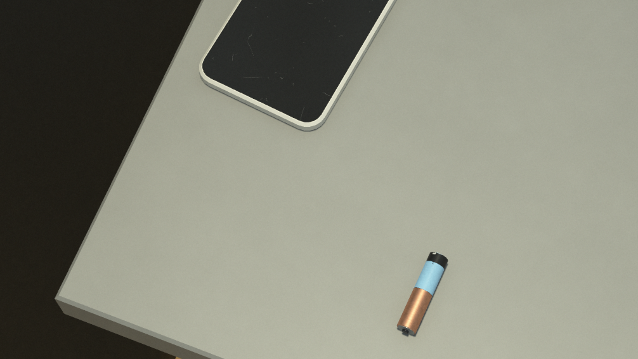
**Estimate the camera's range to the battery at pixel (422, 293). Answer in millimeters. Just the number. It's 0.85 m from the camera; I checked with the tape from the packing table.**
850

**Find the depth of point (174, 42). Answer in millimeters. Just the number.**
1330

